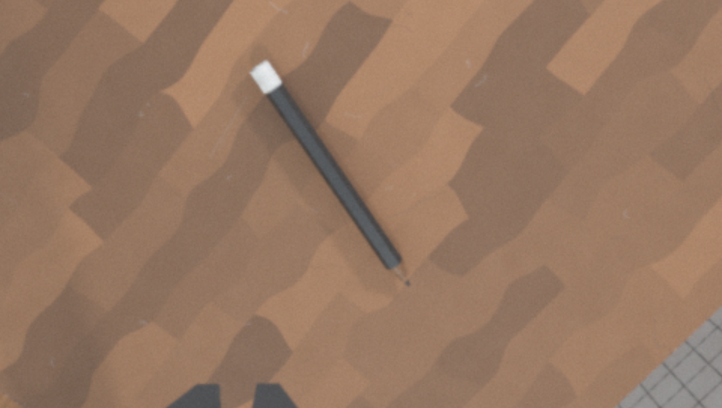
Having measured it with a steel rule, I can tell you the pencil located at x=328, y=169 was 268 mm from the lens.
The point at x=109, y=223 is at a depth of 276 mm.
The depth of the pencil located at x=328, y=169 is 268 mm.
